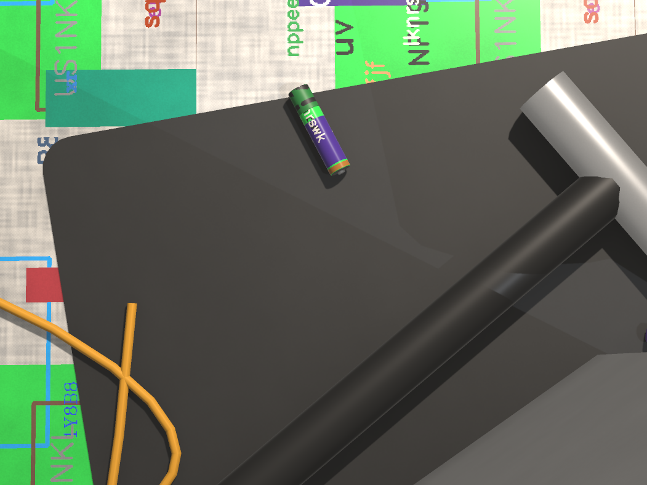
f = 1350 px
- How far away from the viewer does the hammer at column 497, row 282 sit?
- About 0.611 m.
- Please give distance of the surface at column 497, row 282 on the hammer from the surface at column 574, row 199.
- About 0.052 m.
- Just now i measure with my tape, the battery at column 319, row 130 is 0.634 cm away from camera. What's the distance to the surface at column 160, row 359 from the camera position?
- About 0.637 m.
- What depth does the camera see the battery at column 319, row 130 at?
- It looks closer to 0.634 m, so I'd double-check that 0.634 cm.
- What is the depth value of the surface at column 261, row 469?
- About 0.607 m.
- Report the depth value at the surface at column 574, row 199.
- About 0.616 m.
